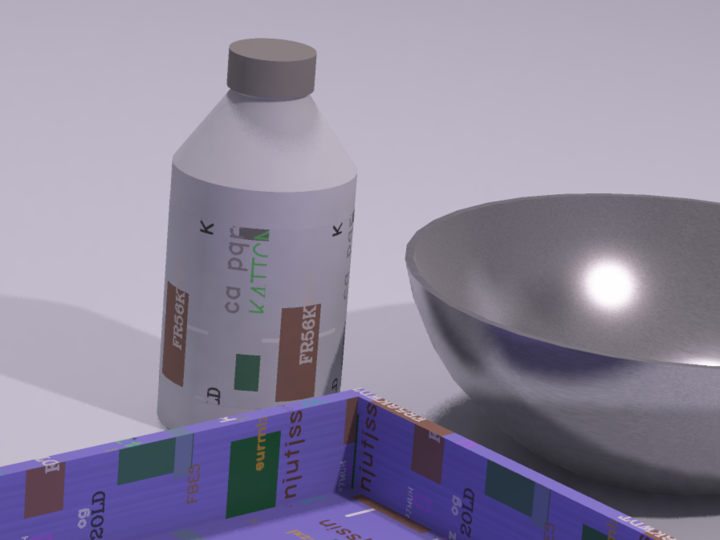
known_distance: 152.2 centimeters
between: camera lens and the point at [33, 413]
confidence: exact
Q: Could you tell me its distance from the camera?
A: 152.2 centimeters.
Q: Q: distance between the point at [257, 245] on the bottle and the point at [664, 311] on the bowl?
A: Approx. 23.1 centimeters.
